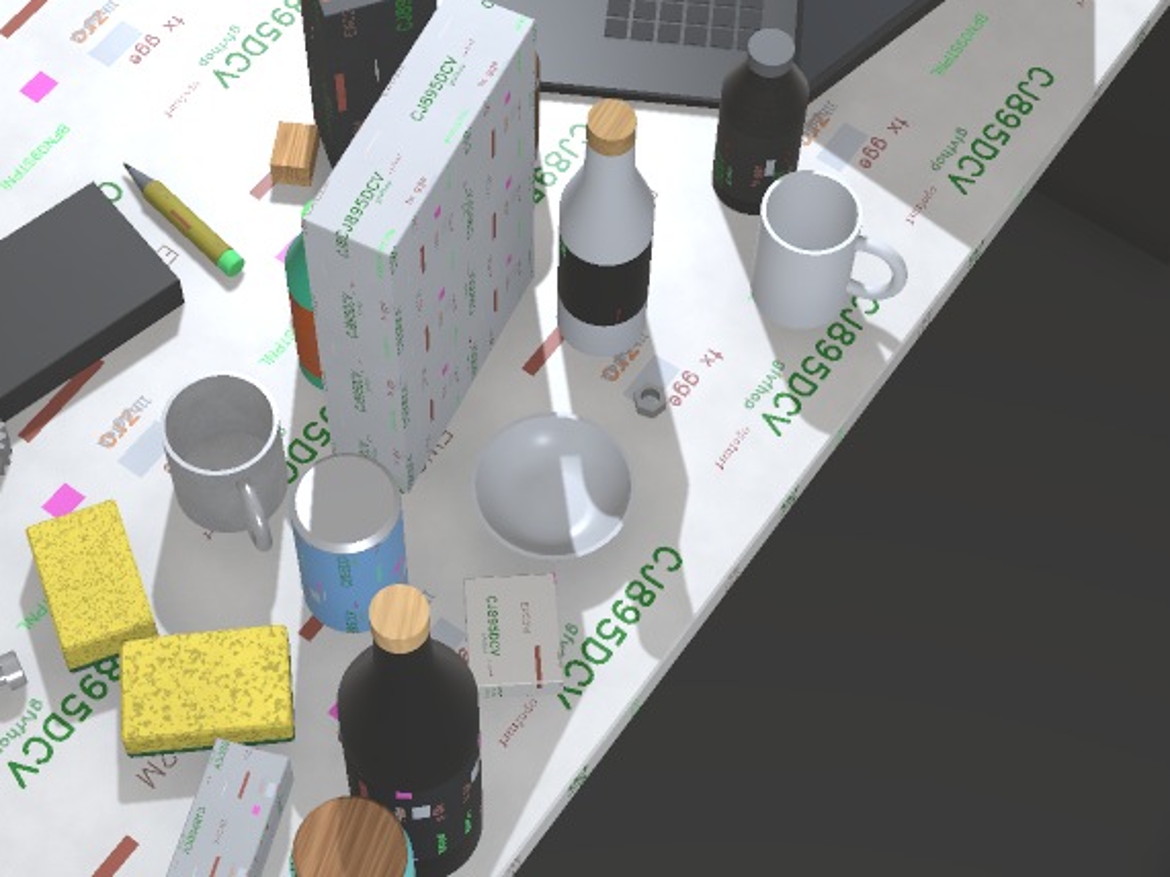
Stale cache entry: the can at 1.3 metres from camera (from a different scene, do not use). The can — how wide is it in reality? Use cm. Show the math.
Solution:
Depth ≈ 149.2 cm
Opposite edges: (295, 548), (403, 537)
Apparent size = √((403 - 295)² + (548 - 537)²) = 109 px
Focal length ≈ 2540 px
Real size = depth · apparent size / focal length = 149.2 · 109 / 2540 = 6.4 cm
